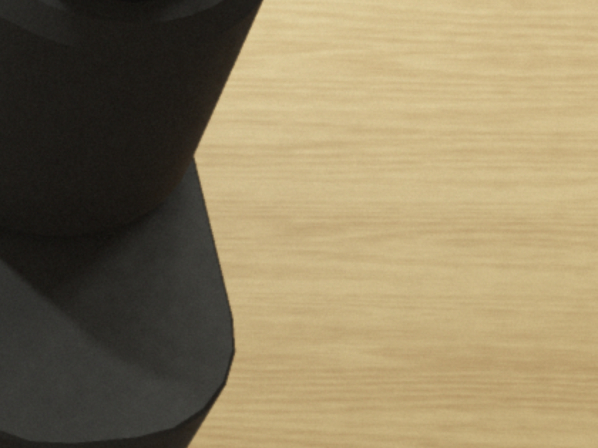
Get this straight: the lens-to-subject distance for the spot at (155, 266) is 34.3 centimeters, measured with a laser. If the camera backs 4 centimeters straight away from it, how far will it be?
38.3 centimeters
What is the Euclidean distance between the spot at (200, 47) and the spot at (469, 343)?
approximately 37.7 centimeters
